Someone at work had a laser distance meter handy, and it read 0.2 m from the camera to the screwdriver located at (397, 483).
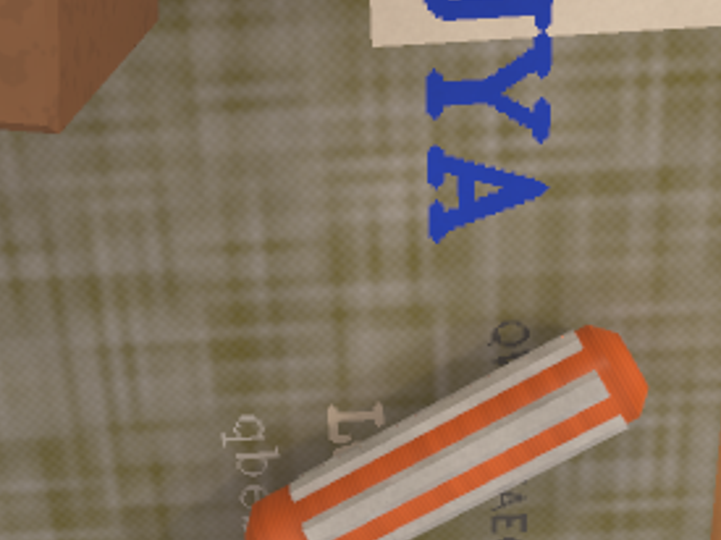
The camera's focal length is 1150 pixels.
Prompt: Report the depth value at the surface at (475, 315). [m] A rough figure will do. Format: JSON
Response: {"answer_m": 0.21}

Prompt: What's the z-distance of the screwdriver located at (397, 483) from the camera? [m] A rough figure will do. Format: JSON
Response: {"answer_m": 0.2}

